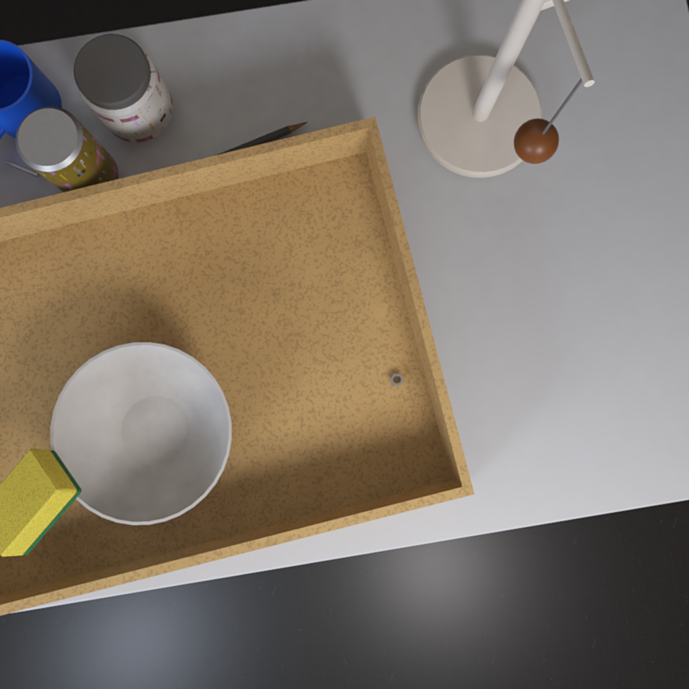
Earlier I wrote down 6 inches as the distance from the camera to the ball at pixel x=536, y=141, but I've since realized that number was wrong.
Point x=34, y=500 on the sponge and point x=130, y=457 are 5 inches apart.
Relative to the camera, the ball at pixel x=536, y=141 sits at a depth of 25 inches.
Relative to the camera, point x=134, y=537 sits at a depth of 31 inches.
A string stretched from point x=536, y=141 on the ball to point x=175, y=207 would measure 16 inches.
